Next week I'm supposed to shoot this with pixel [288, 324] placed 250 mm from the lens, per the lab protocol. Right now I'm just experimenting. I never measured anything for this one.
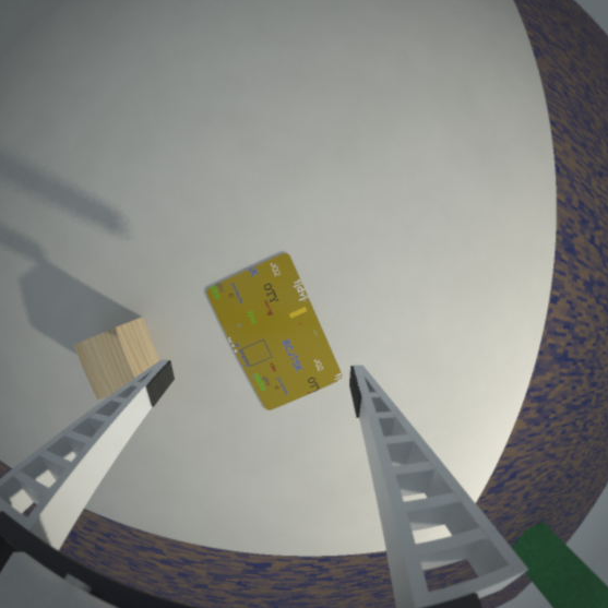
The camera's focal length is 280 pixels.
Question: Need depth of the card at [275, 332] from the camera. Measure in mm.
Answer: ~167 mm.

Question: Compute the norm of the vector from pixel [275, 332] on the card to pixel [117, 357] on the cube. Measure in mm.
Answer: ~92 mm.

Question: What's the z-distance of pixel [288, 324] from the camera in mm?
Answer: ~167 mm.

